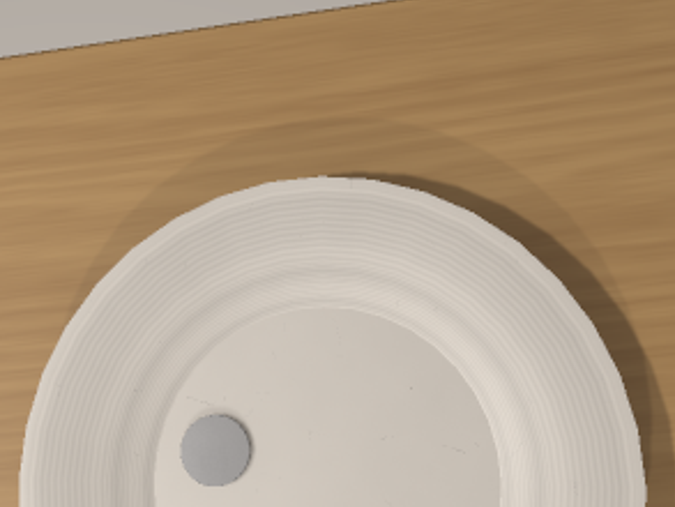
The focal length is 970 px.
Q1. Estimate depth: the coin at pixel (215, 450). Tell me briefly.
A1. Roughly 35.5 centimeters.

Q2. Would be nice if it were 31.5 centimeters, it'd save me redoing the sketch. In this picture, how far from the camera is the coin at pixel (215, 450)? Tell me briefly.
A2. Approximately 35.5 centimeters.

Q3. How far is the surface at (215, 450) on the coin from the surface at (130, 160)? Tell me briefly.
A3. Around 11.9 centimeters, point to point.

